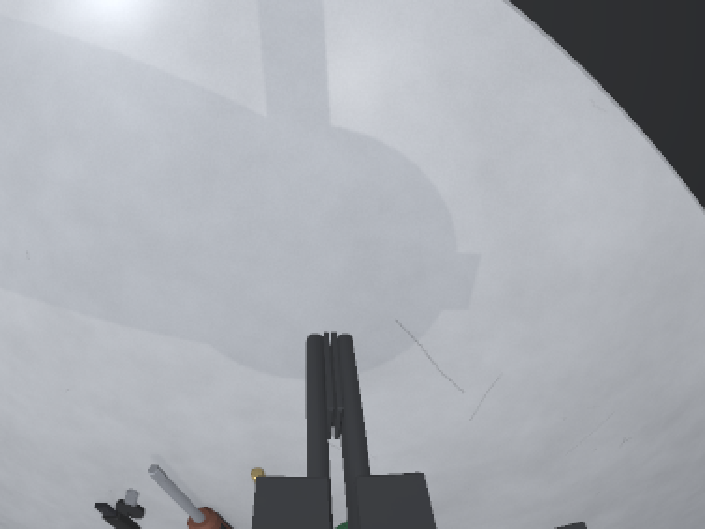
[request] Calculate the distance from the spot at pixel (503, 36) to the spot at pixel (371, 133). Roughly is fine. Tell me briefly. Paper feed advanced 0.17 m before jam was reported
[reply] 0.05 m or so.
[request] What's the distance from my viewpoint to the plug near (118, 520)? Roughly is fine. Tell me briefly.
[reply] Somewhere near 0.26 m.
